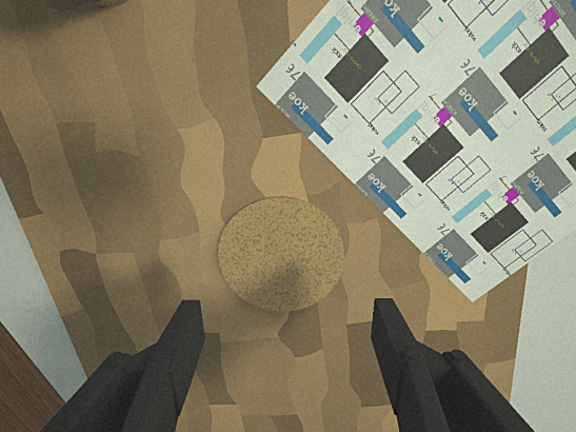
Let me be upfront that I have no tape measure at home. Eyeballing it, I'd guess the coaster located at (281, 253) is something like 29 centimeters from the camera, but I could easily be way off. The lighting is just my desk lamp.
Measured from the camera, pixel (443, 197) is 23.1 centimeters away.
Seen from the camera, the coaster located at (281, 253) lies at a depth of 24.5 centimeters.
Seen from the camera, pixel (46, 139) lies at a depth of 22.8 centimeters.
